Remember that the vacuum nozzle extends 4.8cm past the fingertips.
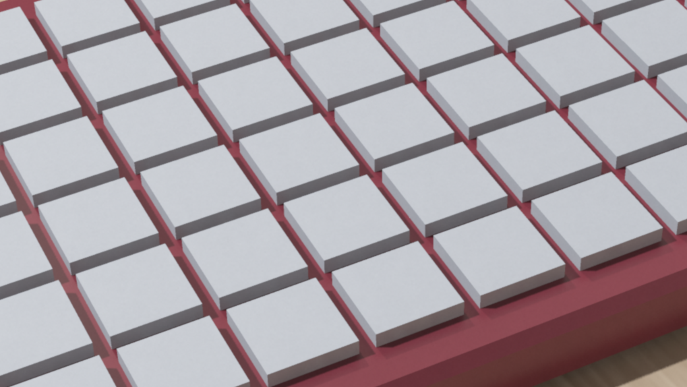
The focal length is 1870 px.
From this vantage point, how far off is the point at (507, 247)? about 31.2cm
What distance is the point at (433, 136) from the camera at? about 33.3cm
